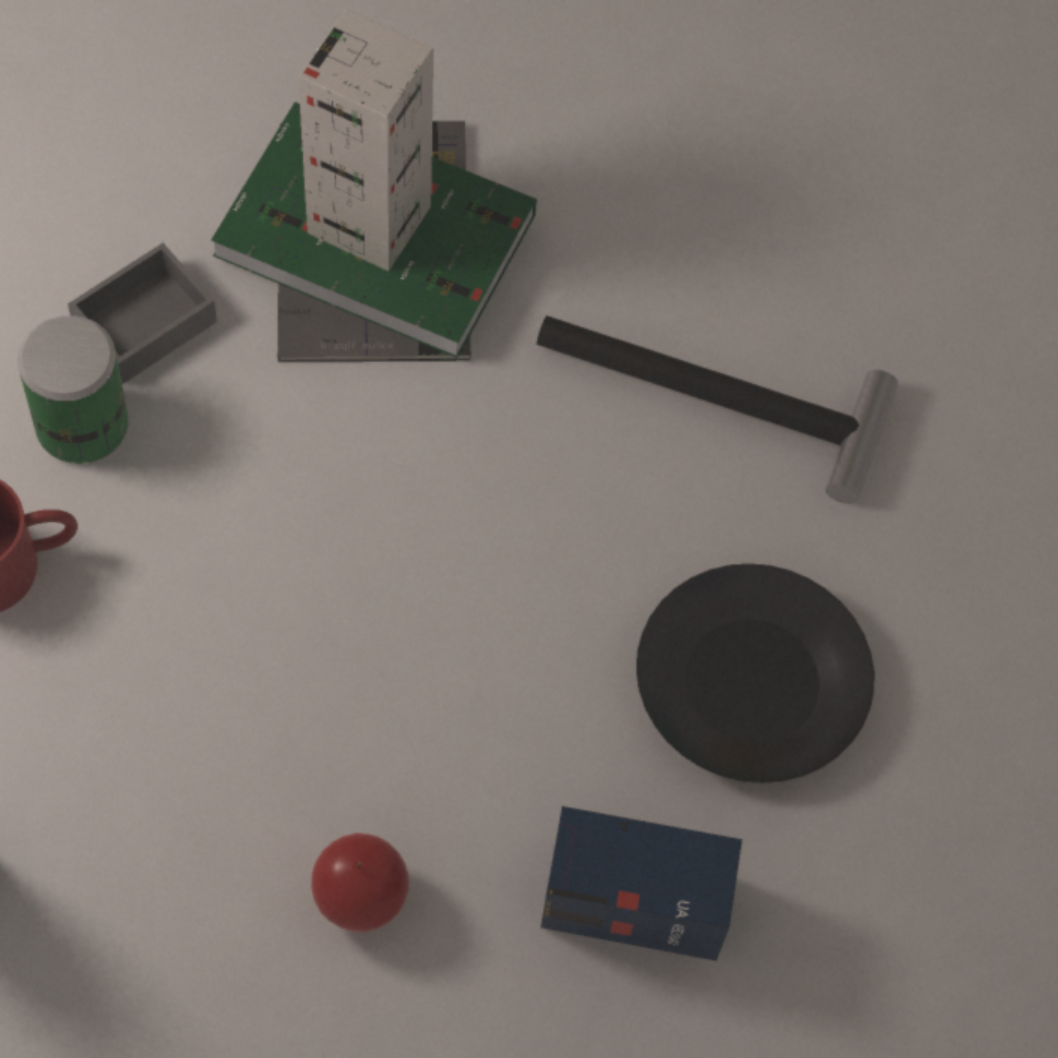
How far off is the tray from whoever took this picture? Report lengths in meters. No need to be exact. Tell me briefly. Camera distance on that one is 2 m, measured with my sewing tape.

The z-distance from the camera to the tray is 2 m.

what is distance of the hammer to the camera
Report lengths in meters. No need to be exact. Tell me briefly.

The z-distance from the camera to the hammer is 1.9 m.

